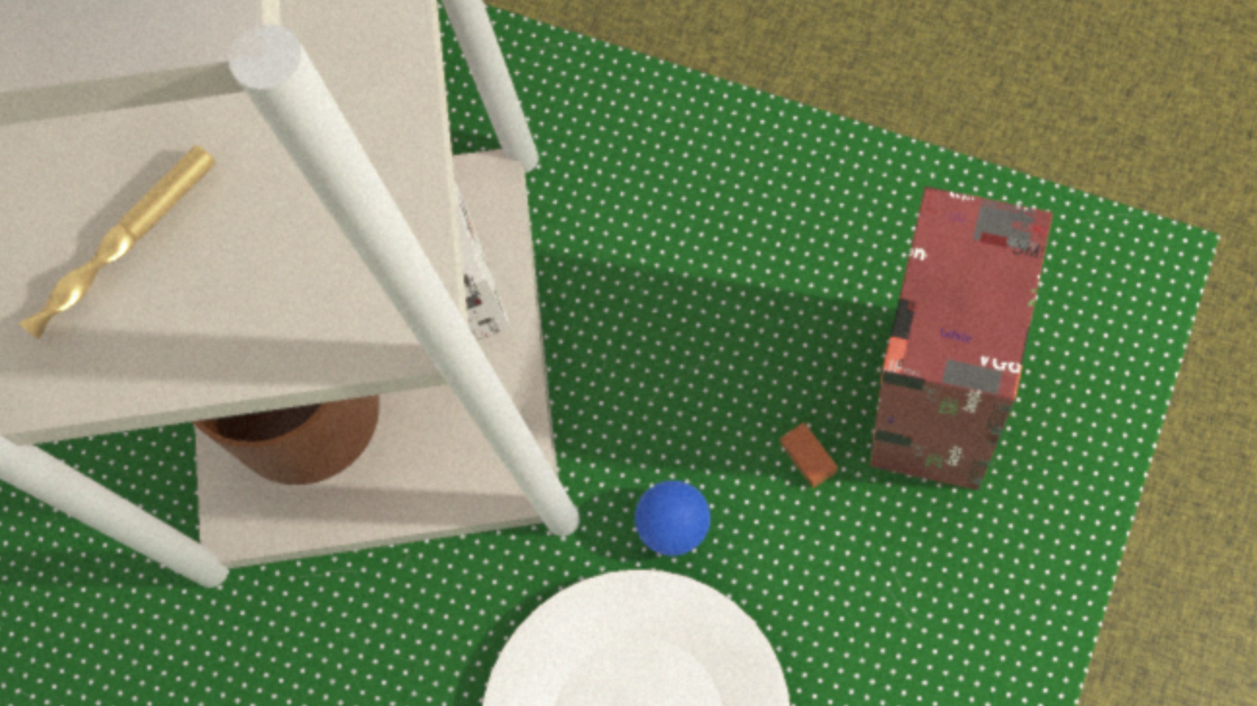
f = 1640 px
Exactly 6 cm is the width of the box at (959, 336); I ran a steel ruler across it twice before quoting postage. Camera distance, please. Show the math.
Actual size = 6.0 cm, as given
Edge pixels: (892, 325), (1023, 352)
Size in pixels = √((1023 - 892)² + (352 - 325)²) = 134 px
Depth = focal length × actual size / size in pixels = 1640 × 6.0 / 134 = 73.4 cm
